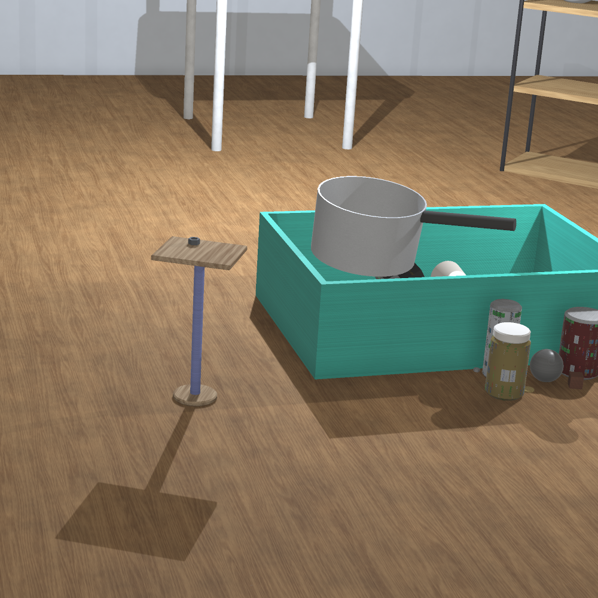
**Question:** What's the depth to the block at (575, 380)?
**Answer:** 220 centimetres.

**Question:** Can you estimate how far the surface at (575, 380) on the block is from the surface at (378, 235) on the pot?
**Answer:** 42 centimetres.

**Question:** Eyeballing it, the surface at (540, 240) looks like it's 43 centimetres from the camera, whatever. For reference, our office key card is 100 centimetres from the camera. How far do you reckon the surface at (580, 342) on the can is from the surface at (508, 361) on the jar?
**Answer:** 18 centimetres.

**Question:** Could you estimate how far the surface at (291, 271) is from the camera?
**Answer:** 228 centimetres.

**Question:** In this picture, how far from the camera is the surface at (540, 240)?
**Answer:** 264 centimetres.

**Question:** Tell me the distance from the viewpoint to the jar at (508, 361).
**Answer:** 211 centimetres.

